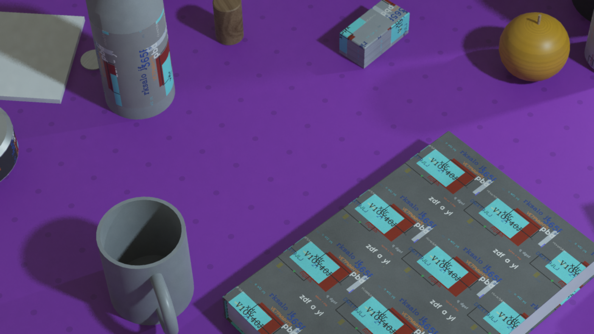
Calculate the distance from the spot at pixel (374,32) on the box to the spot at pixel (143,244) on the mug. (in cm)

30 cm

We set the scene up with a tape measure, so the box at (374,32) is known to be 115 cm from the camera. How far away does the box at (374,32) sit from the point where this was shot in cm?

115 cm

